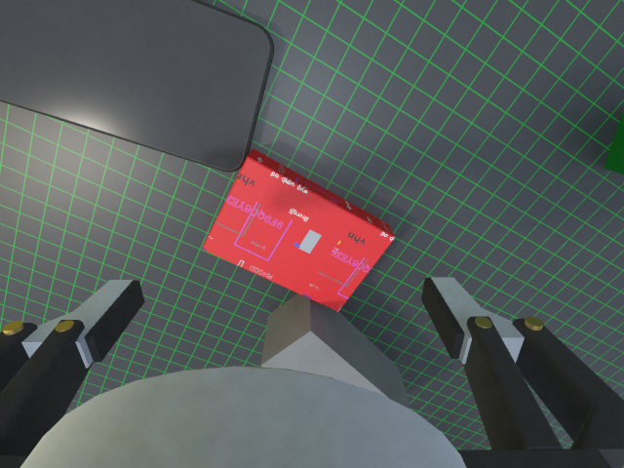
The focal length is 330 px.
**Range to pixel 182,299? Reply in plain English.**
Pixel 182,299 sits about 233 millimeters away.

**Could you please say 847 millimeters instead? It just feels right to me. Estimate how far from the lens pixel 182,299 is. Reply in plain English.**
Approximately 233 millimeters.

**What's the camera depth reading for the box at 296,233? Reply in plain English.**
The box at 296,233 sits about 188 millimeters away.

